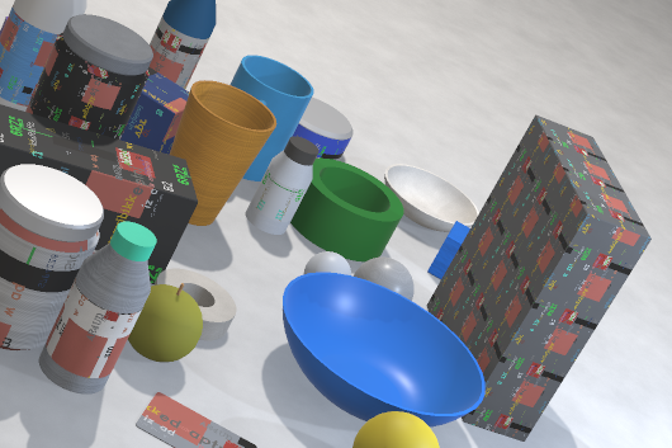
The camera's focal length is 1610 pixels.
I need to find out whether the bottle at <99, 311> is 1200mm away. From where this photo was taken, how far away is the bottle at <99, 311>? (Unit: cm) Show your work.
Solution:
Physical span: about 13.0 cm
Edges: (64, 387), (140, 226)
Apparent span = sqrt((140 - 64)^2 + (387 - 226)^2) = 178 px
Depth = focal length * physical span / apparent span = 1610 * 13.0 / 178 = 117.6 cm
